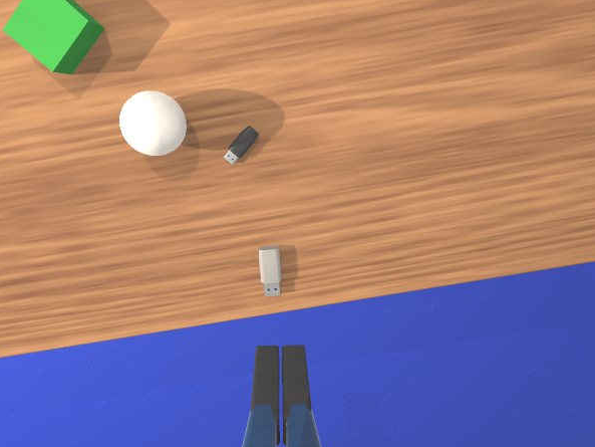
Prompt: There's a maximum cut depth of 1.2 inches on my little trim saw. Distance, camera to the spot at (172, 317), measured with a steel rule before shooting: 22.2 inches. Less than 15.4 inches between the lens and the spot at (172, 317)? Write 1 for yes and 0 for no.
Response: 0

